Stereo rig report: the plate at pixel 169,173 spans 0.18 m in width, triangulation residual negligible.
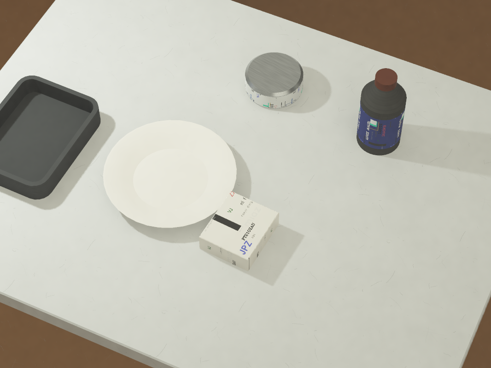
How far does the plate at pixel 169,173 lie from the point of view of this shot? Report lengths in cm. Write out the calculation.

True span = 18.0 cm (from the question)
Opposite edges: (103, 174), (236, 174)
Span in pixels = 236 - 103 = 133 px
Focal length ≈ 1210 px
Depth = focal length * true span / span in pixels = 1210 * 18.0 / 133 = 163.8 cm
